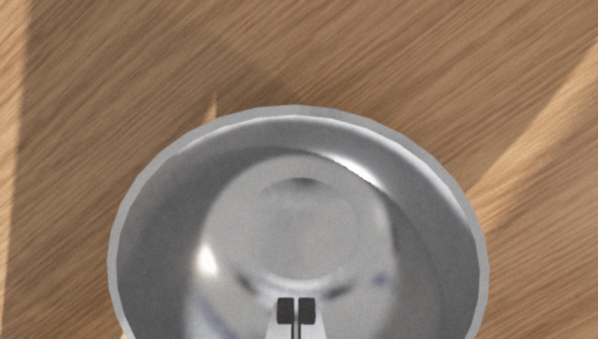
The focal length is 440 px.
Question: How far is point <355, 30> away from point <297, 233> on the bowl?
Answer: Measured point to point, point <297, 233> on the bowl and point <355, 30> are 0.085 m apart.

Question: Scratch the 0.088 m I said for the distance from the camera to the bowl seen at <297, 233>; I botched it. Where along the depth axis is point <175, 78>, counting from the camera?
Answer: Seen from the camera, point <175, 78> lies at a depth of 0.172 m.

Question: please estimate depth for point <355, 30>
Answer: Along the camera's viewing axis, point <355, 30> is 0.163 m out.

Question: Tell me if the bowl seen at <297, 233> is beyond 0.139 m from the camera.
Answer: yes

